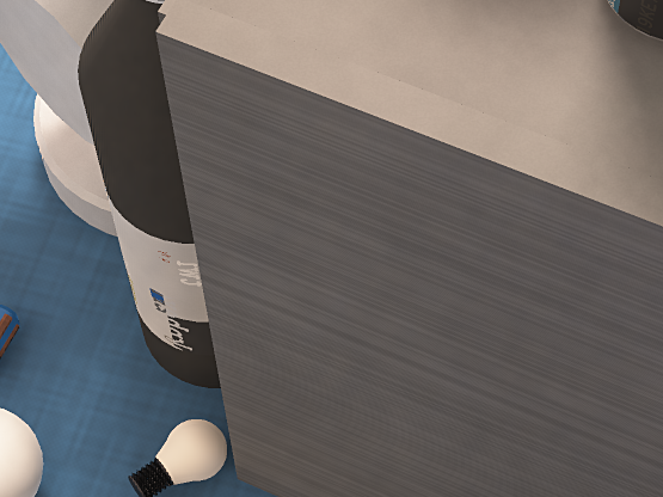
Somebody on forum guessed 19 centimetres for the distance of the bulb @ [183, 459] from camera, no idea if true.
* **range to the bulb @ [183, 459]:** 89.8 centimetres
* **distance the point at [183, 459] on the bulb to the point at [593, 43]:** 39.6 centimetres
